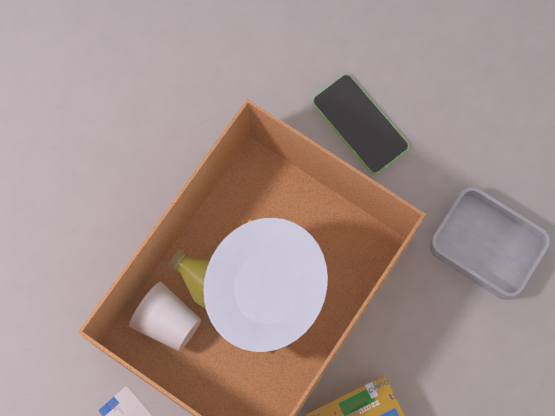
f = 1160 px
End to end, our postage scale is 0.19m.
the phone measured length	0.16m.
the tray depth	1.75m.
